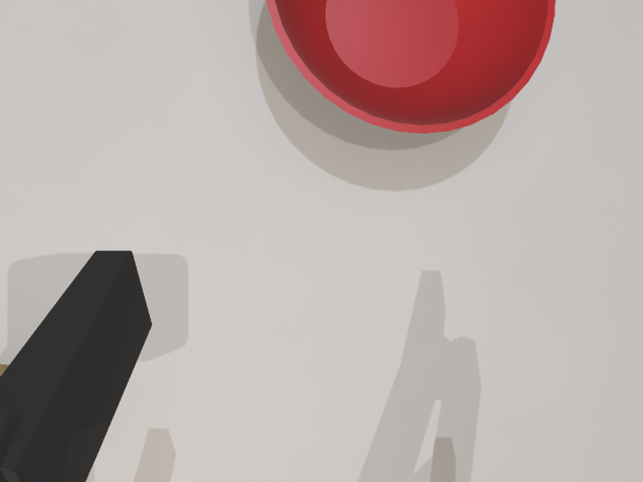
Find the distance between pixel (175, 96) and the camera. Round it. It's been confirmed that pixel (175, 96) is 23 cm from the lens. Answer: 23 cm
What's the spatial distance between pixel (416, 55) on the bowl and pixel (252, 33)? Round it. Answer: 7 cm
